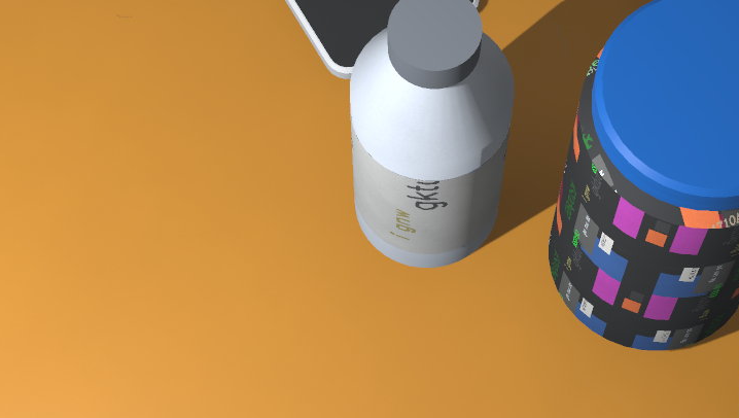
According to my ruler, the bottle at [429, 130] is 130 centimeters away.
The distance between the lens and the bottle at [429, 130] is 130 centimeters.
